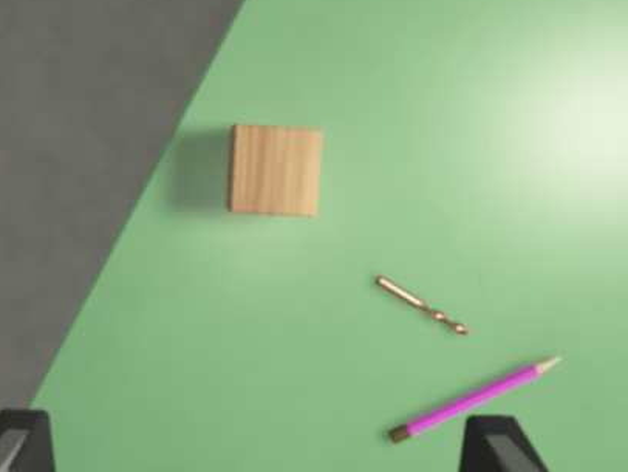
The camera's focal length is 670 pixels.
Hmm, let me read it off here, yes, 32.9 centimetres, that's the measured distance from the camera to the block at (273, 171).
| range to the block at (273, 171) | 32.9 centimetres |
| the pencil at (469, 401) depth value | 39.9 centimetres |
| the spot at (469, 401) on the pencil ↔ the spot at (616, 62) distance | 20.9 centimetres |
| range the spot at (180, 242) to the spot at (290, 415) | 12 centimetres |
